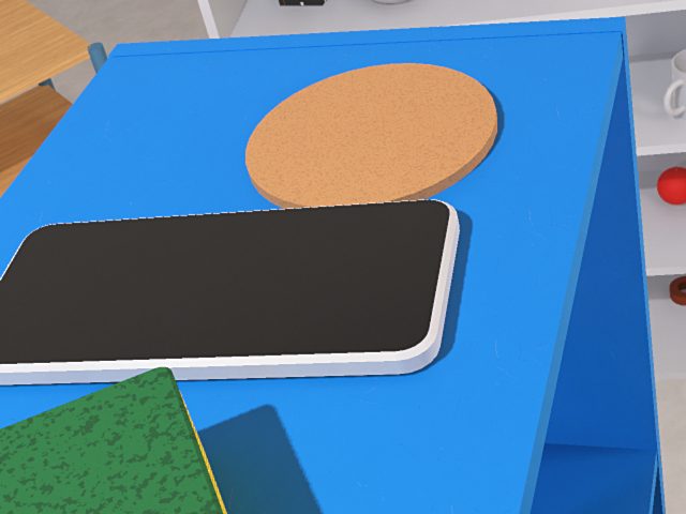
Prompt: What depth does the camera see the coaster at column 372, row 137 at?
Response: The coaster at column 372, row 137 sits about 428 mm away.

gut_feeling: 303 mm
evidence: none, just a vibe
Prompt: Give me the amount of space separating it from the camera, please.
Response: Its depth is about 428 mm.

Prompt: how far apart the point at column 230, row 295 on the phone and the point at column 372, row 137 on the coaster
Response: About 90 mm apart.

